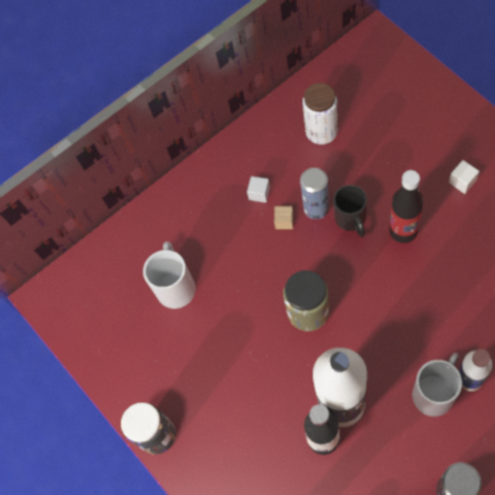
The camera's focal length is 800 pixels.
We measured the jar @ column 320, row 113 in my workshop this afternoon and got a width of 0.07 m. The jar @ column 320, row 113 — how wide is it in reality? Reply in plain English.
0.07 m
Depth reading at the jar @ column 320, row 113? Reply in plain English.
Depth: 1.74 m.
